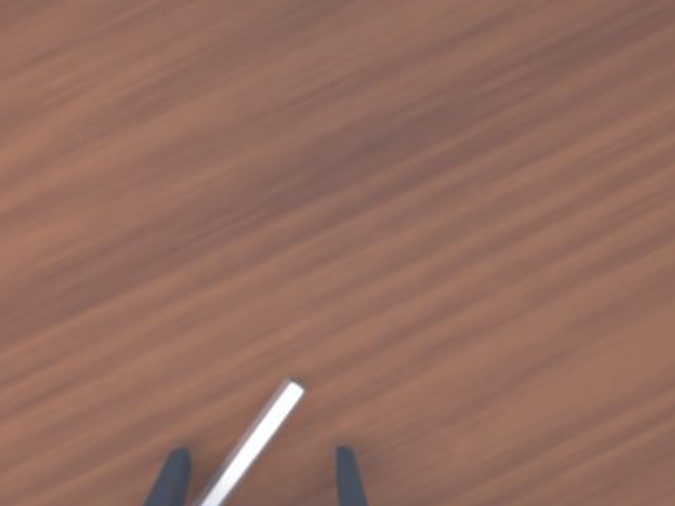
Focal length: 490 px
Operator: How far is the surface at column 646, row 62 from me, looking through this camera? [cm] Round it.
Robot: approx. 10 centimetres
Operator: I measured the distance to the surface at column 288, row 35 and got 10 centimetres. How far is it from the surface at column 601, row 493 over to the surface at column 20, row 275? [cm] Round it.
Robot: approx. 13 centimetres
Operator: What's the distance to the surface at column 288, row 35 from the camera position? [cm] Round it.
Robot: 10 centimetres
